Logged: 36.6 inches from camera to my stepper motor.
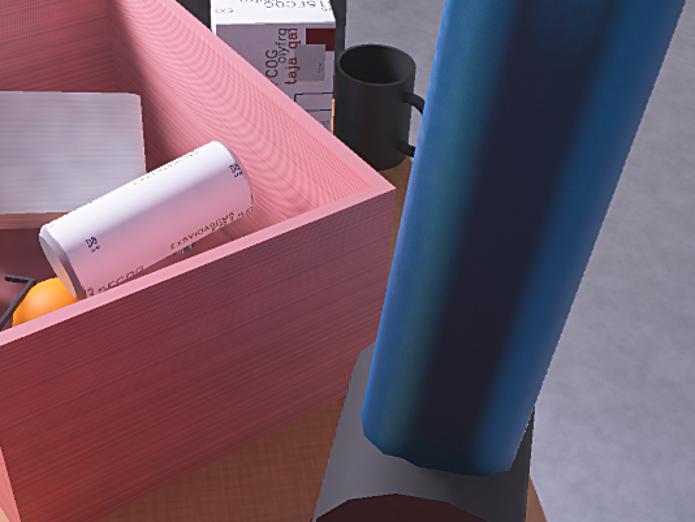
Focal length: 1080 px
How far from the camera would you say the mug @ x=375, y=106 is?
36.1 inches
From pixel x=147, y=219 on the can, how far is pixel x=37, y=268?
7.2 inches
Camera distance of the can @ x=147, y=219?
27.3 inches
